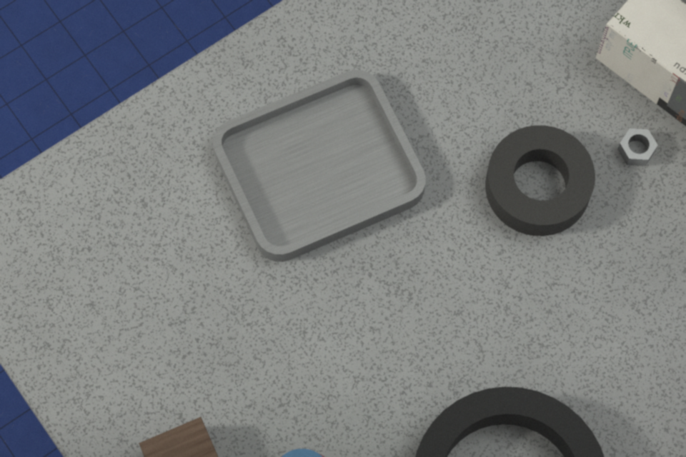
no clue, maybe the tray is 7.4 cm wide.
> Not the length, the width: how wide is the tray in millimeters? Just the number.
106
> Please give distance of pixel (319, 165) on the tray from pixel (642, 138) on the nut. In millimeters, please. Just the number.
191
